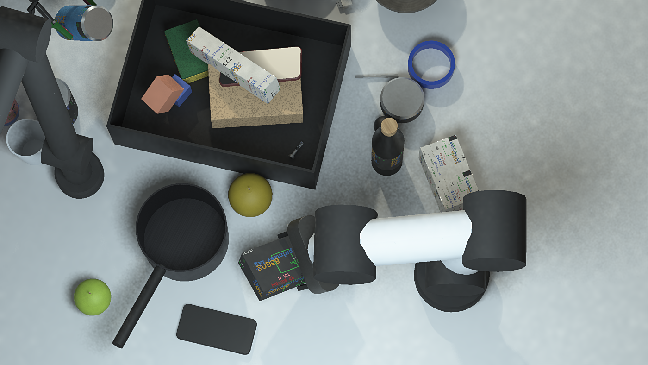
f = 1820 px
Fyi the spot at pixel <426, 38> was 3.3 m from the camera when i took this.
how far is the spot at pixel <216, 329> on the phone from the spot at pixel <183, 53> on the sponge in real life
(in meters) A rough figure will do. 0.5 m
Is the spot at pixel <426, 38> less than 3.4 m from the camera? yep
